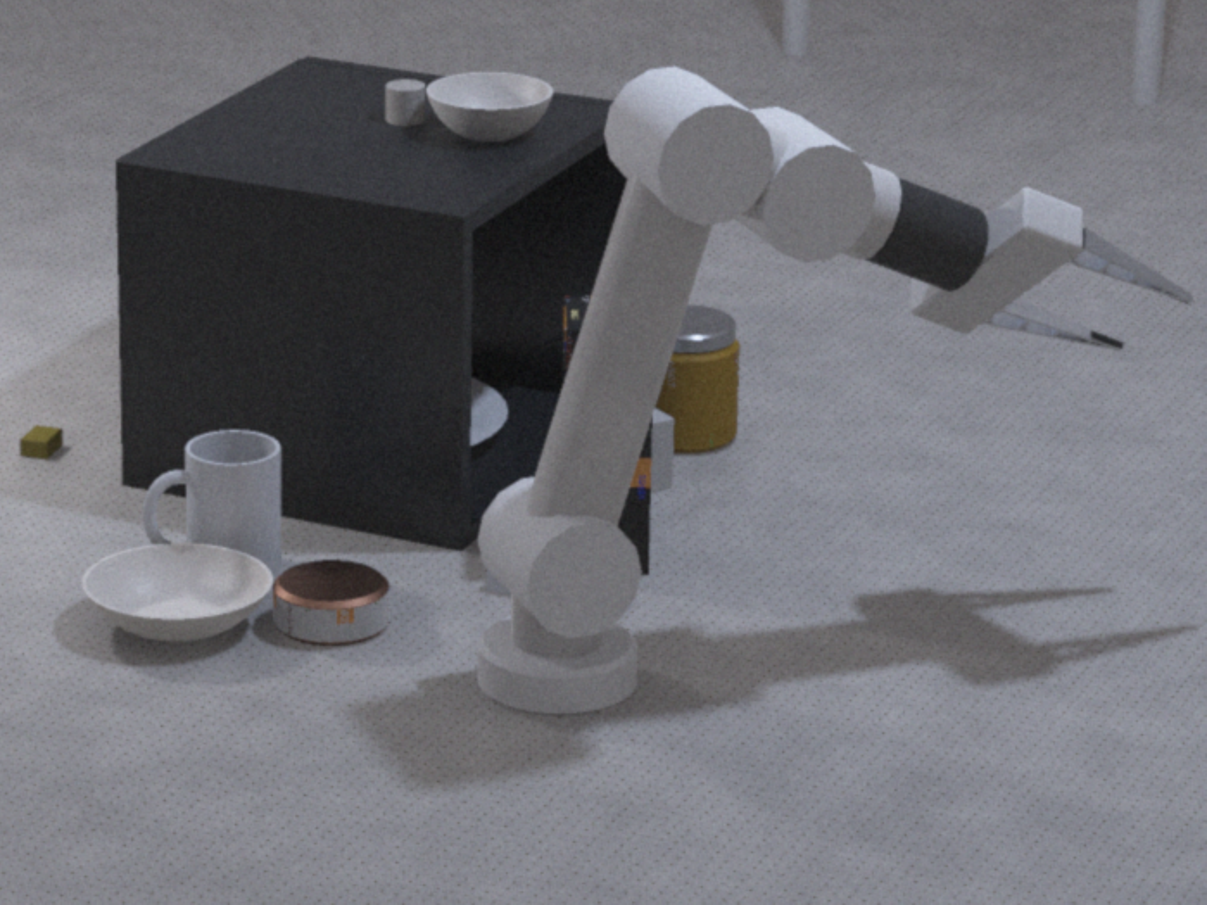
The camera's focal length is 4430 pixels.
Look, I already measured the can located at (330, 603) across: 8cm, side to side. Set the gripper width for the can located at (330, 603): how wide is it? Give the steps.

Real size ≈ 8.0 cm (given)
So the width is 8.0 cm.
